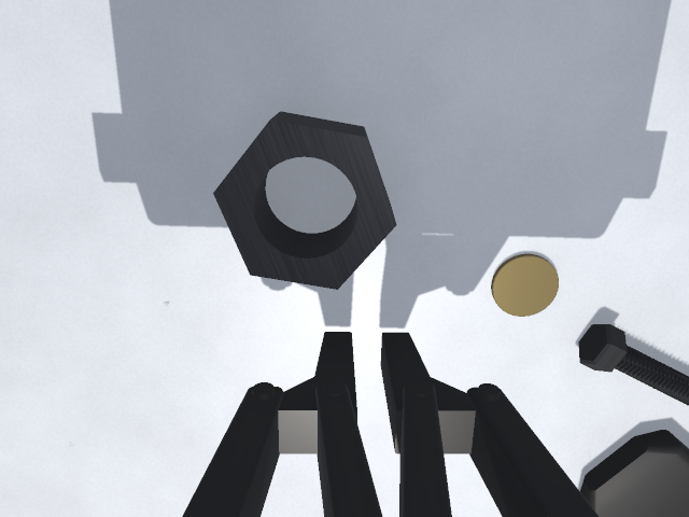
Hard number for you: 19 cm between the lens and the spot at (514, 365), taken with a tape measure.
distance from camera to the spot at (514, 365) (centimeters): 19
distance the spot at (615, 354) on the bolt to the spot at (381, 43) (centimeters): 11.8
